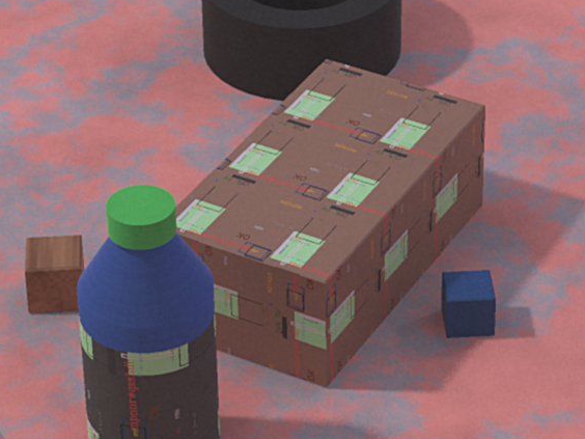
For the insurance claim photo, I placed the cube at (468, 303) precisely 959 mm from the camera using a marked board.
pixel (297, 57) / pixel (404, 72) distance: 56 mm
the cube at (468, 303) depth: 959 mm
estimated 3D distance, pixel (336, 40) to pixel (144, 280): 259 mm
